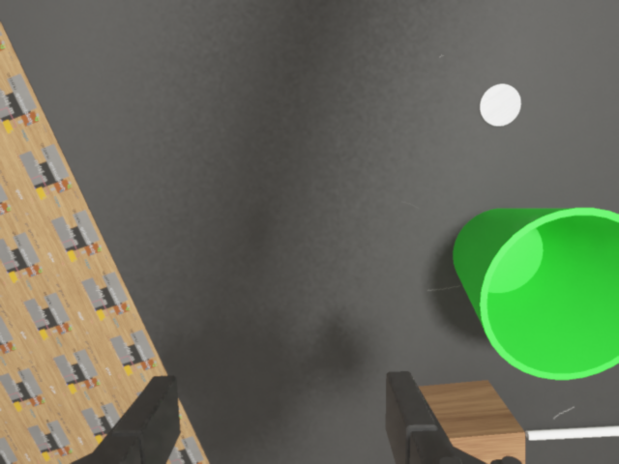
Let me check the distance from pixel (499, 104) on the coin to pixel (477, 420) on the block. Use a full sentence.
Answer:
Measured in 3D, the distance from pixel (499, 104) on the coin to pixel (477, 420) on the block is 19.3 cm.
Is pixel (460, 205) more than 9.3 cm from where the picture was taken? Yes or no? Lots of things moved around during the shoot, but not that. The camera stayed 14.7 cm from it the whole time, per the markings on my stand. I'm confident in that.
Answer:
Yes.
